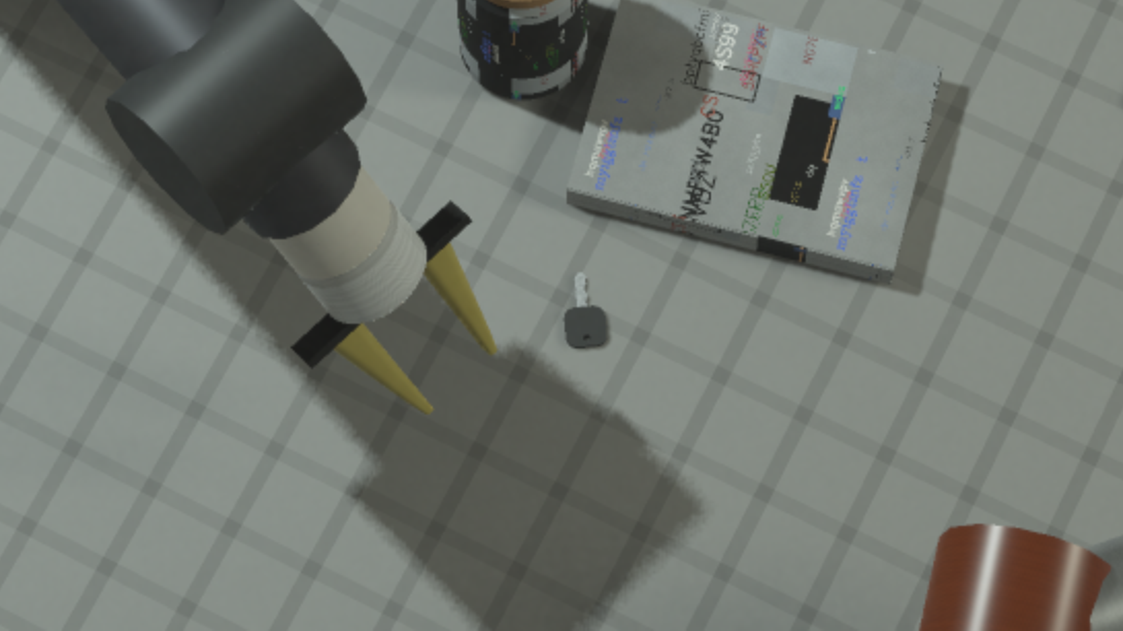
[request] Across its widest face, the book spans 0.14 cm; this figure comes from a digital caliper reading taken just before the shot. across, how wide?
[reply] It looks closer to 0.14 meters, so I'd double-check that 0.14 cm.
